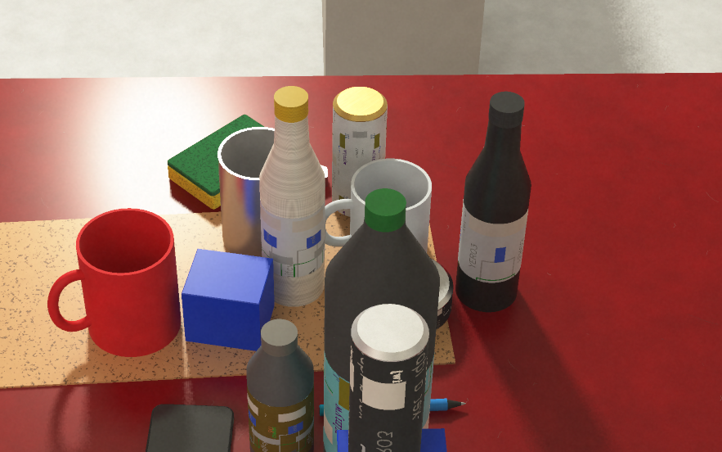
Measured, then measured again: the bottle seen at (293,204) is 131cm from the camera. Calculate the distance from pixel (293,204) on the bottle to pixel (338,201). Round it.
9cm.
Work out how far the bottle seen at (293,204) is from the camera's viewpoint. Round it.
131cm.
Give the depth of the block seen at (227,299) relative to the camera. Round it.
132cm.
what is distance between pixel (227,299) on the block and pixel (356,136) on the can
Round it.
21cm.
